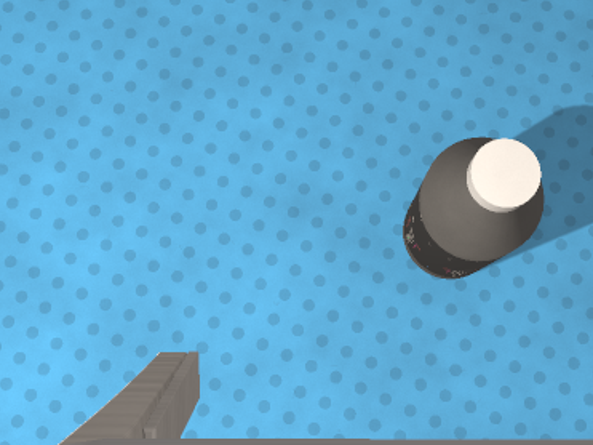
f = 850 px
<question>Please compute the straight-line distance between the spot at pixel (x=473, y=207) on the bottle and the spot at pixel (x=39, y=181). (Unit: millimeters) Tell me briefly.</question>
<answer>Roughly 304mm in a straight line.</answer>
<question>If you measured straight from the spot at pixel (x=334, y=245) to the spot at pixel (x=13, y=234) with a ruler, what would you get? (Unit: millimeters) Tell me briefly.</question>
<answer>Close to 203mm.</answer>
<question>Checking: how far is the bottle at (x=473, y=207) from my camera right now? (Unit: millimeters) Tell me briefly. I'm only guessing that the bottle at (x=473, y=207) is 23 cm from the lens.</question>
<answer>Depth: 379mm.</answer>
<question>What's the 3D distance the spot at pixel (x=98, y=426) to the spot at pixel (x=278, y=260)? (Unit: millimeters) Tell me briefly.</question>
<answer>Roughly 421mm.</answer>
